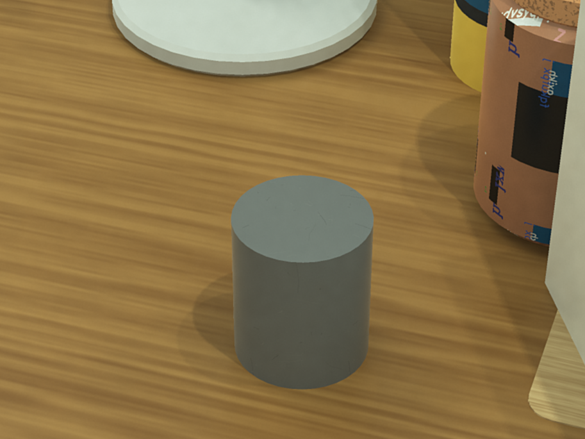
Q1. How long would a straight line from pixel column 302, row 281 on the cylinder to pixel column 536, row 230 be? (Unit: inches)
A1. Around 5.9 in, point to point.

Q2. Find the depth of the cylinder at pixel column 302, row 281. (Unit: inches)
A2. It's roughly 25.3 in from the lens.

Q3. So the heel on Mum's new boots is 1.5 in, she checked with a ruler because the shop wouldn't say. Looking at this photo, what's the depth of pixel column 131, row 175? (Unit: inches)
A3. Around 31.5 in.

